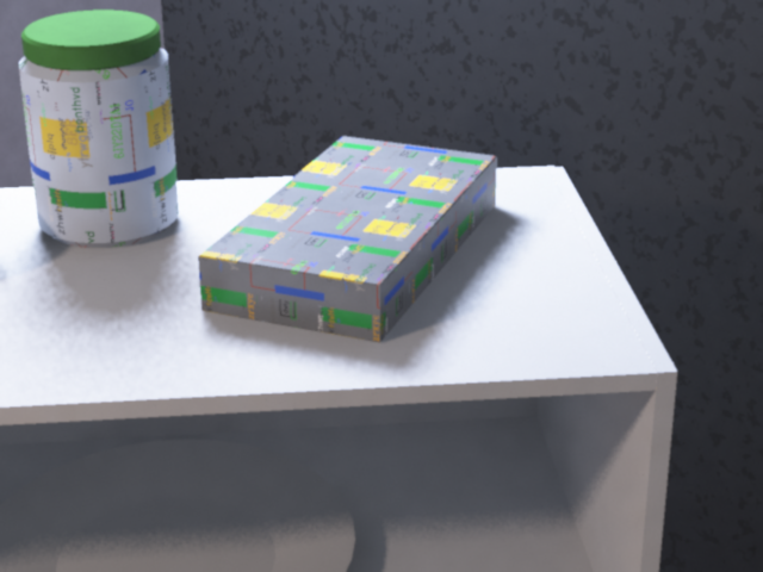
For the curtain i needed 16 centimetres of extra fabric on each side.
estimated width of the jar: 8.6 centimetres.
